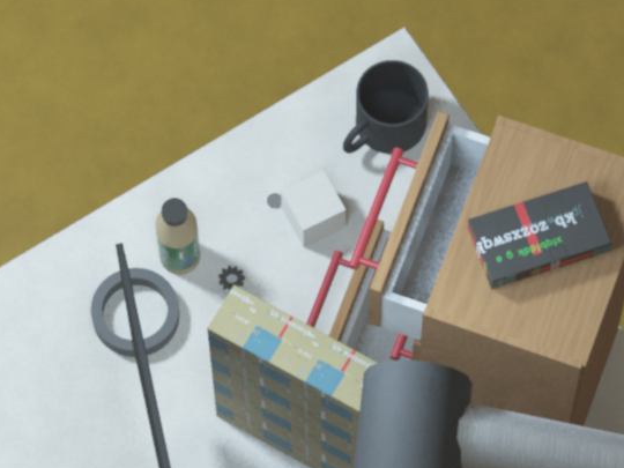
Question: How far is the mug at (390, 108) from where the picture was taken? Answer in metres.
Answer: Relative to the camera, the mug at (390, 108) sits at a depth of 3.96 metres.

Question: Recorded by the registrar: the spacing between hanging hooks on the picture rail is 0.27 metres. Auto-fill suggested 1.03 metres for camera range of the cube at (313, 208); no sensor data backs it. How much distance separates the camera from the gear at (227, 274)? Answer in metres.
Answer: Measured from the camera, the gear at (227, 274) is 3.88 metres away.

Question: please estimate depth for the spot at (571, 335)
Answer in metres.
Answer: The spot at (571, 335) has a depth from the camera of 3.34 metres.

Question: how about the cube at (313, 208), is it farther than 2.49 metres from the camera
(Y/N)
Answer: Y

